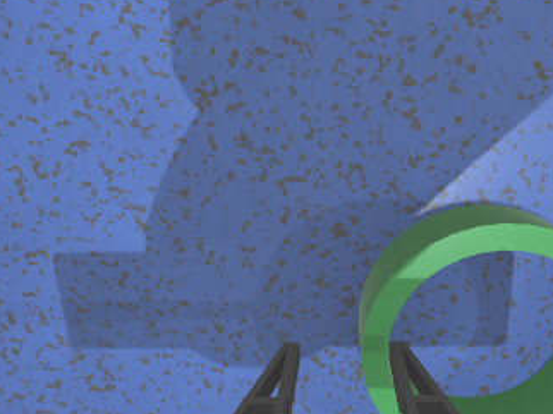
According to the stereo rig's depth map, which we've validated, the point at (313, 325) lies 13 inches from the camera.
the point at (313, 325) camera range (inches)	13
